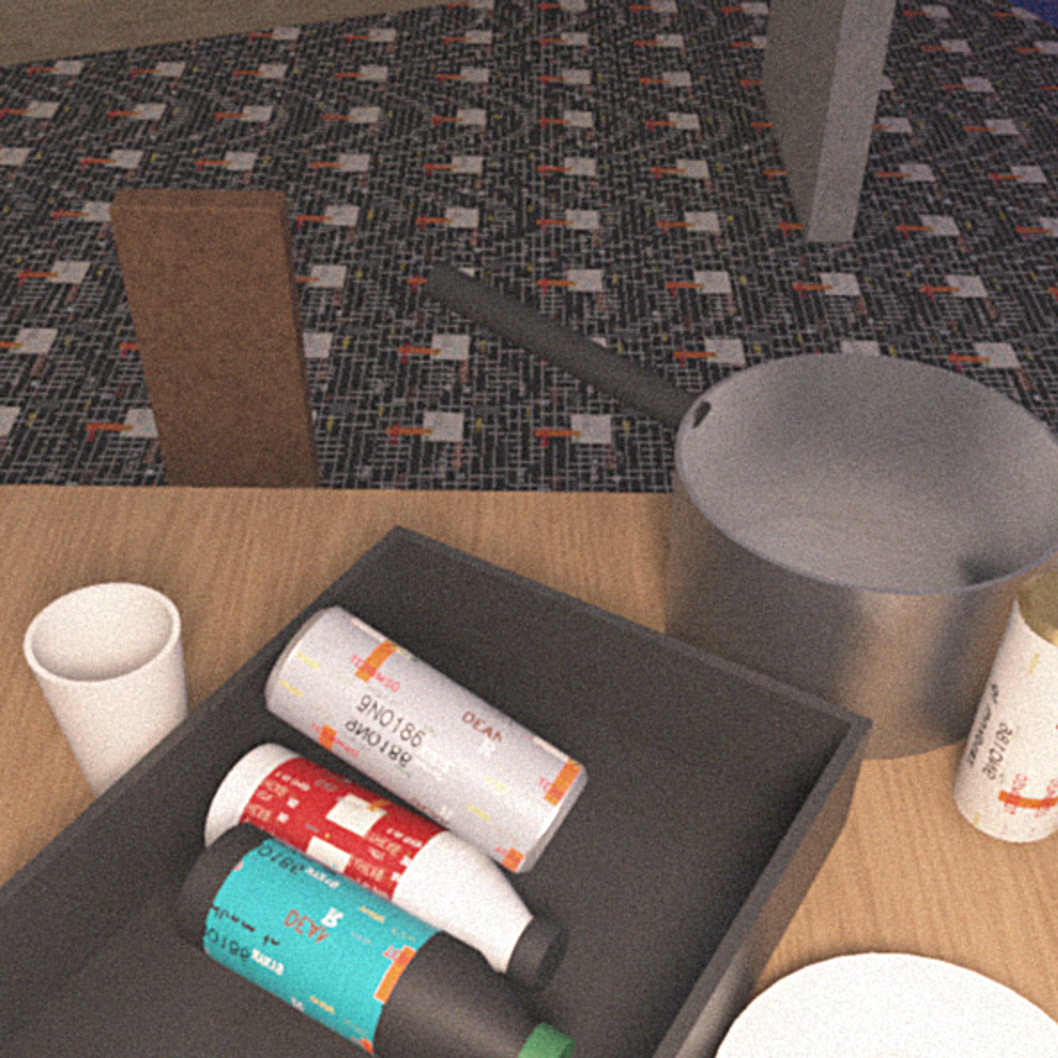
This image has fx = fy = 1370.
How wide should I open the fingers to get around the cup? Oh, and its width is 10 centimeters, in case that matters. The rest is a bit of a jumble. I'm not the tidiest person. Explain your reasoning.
Actual size = 10.0 cm (given)
There's nothing to calculate: the width is 10.0 cm.
